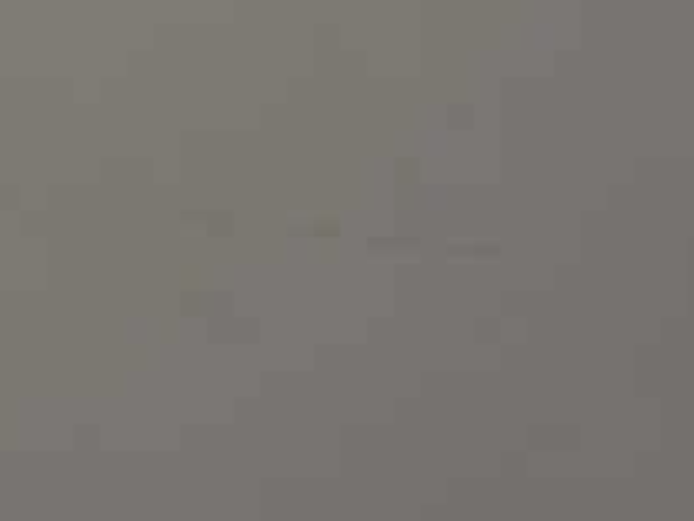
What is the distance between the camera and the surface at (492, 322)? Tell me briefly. About 14.4 centimetres.
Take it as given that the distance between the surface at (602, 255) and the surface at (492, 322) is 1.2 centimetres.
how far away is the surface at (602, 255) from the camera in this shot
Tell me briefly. 14.3 centimetres.
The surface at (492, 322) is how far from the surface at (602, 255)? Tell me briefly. It comes to 1.2 centimetres.
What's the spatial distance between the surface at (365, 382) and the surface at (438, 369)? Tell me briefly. I get 0.7 centimetres.
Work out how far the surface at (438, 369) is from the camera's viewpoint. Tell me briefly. The depth is 14.5 centimetres.
